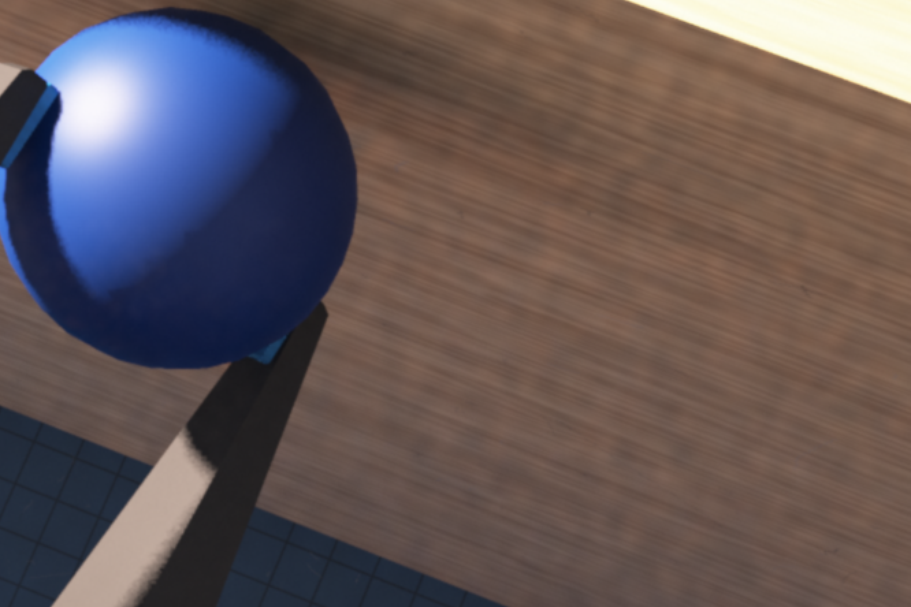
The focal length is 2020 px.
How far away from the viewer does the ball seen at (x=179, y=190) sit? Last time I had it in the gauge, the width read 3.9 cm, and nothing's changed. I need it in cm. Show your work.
Real span = 3.9 cm (given)
Edges: (32, 132), (345, 256)
Span in pixels = √((345 − 32)² + (256 − 132)²) = 337 px
Distance from the camera = focal length × real span ÷ span in pixels = 2020 × 3.9 ÷ 337 = 23.4 cm
